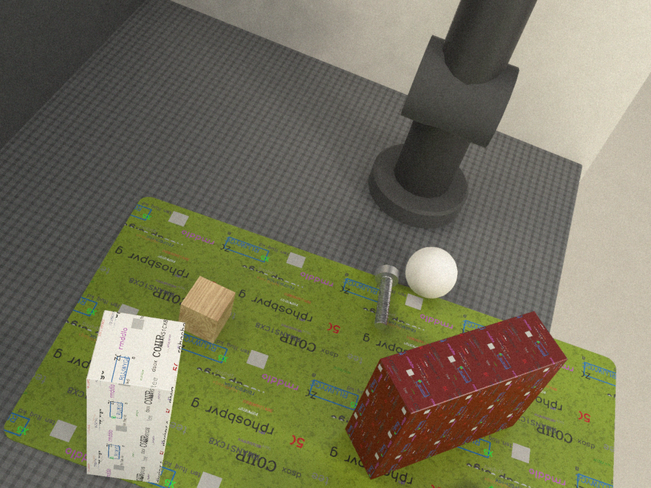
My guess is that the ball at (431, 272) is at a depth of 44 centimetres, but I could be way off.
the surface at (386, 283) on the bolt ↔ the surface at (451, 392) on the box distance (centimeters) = 26.4
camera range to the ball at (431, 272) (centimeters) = 104.3
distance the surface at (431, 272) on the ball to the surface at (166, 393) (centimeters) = 43.6
